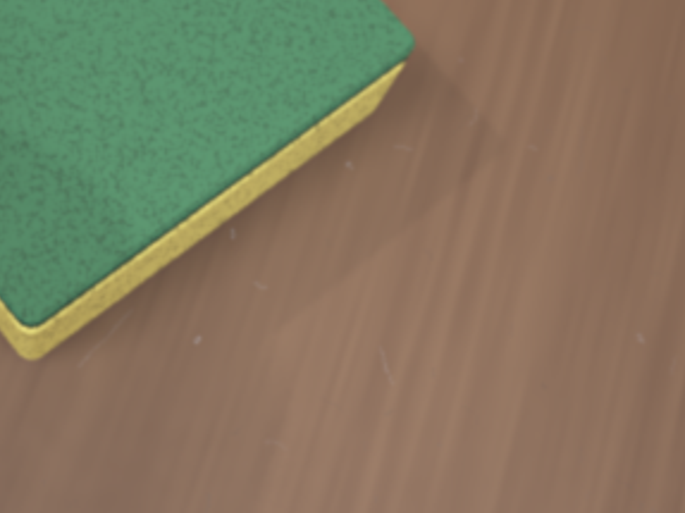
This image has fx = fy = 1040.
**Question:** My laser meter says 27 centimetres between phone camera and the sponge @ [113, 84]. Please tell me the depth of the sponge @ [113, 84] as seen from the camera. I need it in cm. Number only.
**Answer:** 27

